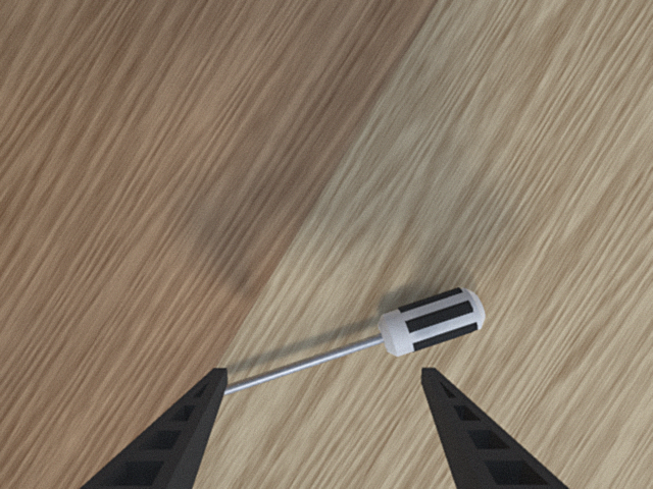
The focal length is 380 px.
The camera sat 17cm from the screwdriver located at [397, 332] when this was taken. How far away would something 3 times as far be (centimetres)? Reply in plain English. It works out to 51cm.
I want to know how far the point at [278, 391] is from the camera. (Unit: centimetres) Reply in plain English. That's 19.2cm.
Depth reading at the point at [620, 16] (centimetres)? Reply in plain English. It's 18.6cm away.
